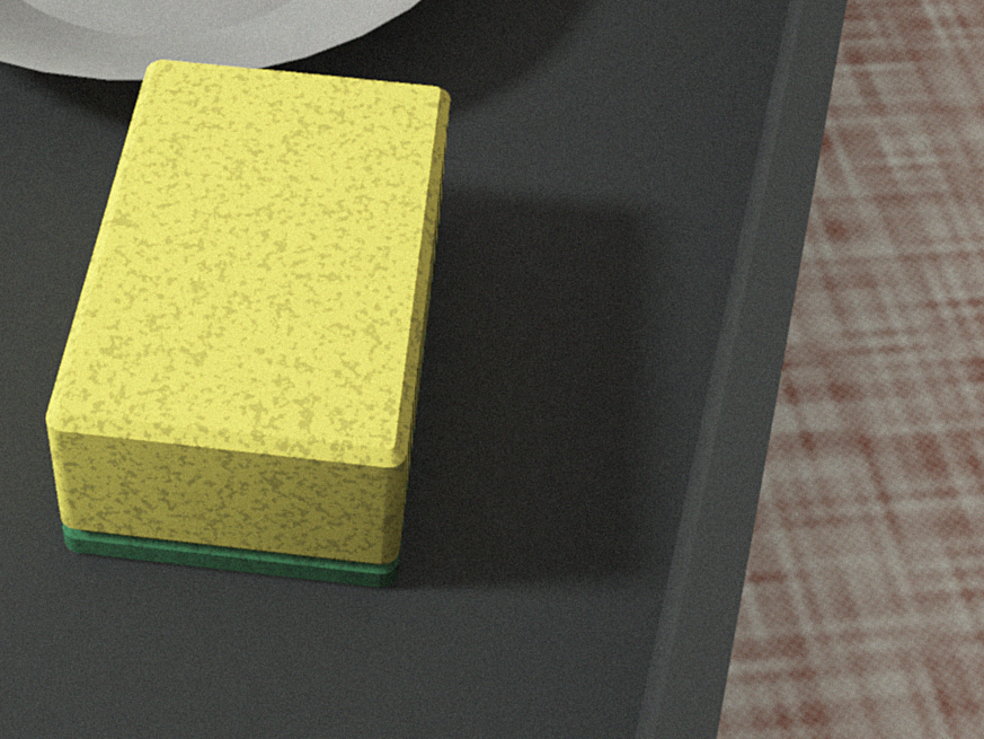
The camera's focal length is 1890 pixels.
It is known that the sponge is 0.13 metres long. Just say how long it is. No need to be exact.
0.13 metres
